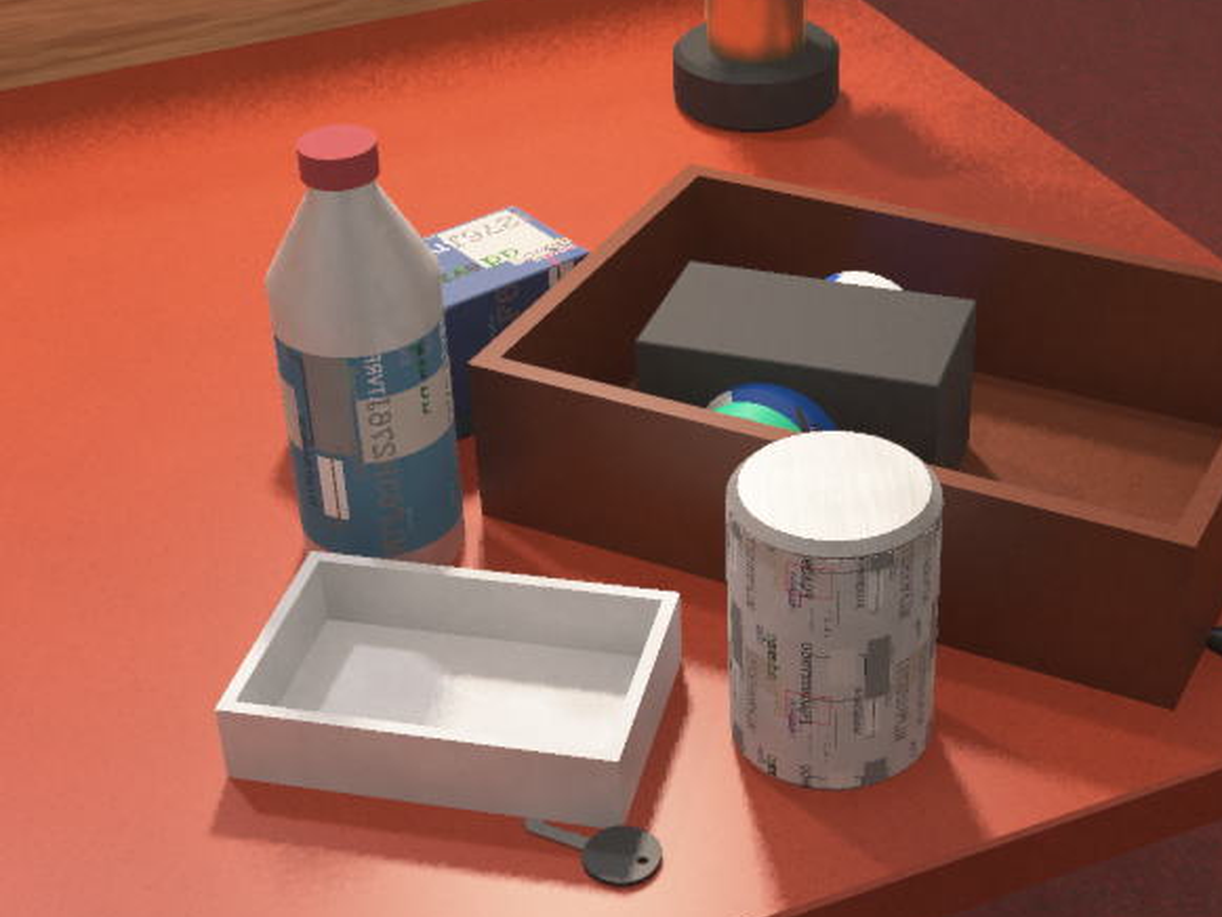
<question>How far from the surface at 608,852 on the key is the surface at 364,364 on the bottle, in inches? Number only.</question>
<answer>8.3</answer>
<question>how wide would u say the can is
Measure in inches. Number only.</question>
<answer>2.8</answer>
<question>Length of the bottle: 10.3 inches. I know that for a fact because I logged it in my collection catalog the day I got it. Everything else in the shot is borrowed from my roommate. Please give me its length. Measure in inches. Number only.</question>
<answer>10.3</answer>
